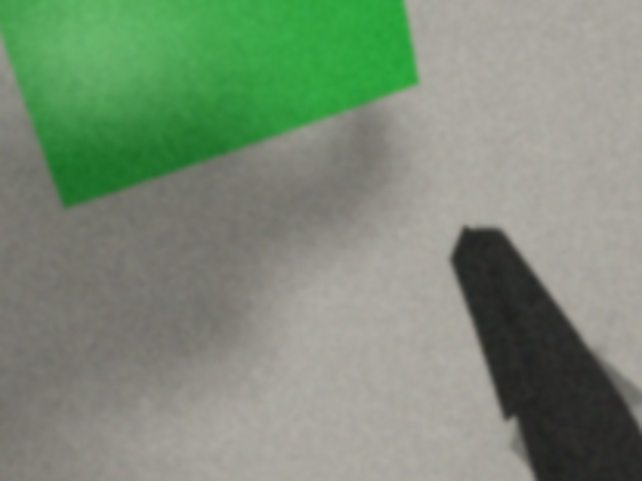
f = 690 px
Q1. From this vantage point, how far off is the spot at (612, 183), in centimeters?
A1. 19.8 centimeters

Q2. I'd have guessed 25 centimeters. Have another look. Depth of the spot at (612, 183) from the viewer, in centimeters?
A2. 19.8 centimeters

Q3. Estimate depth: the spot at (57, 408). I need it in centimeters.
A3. 15.6 centimeters

